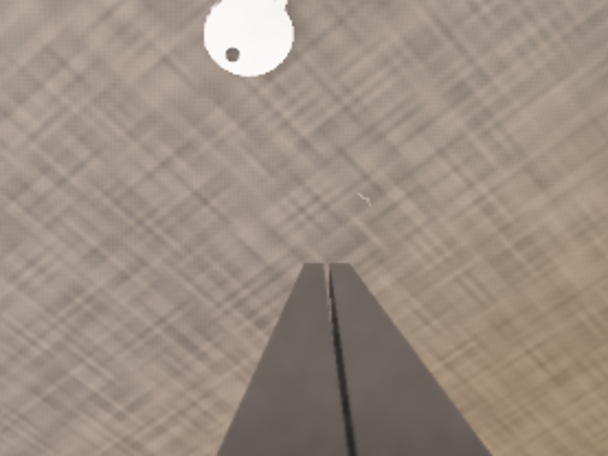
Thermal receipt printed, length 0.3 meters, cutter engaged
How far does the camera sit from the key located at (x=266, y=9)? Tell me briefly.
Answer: Approximately 0.217 meters.
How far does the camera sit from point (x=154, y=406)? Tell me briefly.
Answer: The depth is 0.291 meters.
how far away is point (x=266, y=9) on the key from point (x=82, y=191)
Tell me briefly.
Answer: roughly 0.072 meters
